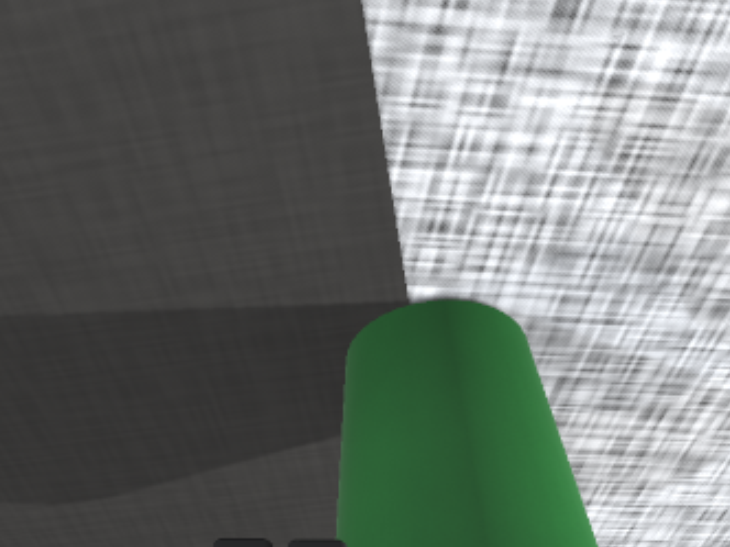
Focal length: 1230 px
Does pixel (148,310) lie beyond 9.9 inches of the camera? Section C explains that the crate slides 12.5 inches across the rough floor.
yes
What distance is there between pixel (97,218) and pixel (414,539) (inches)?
3.9 inches
